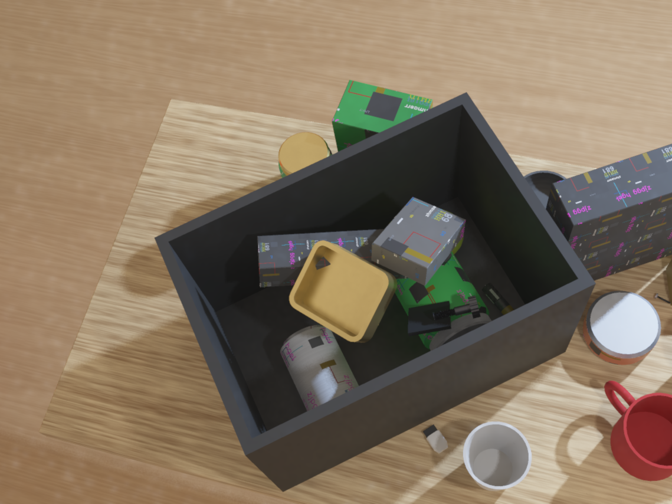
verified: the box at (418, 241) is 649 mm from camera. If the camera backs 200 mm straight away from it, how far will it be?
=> 849 mm.
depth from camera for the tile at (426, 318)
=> About 673 mm.
